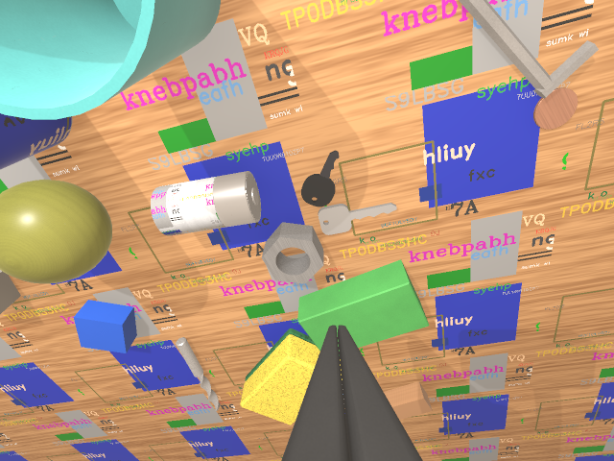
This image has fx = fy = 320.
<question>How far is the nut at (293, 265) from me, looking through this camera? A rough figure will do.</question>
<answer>about 24 centimetres</answer>
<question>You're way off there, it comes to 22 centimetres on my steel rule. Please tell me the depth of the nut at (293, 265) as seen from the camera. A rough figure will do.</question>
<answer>22 centimetres</answer>
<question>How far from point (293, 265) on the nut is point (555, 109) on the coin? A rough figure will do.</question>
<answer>about 17 centimetres</answer>
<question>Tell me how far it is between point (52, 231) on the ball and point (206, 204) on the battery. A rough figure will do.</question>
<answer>about 8 centimetres</answer>
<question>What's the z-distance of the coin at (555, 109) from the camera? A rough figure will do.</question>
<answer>about 17 centimetres</answer>
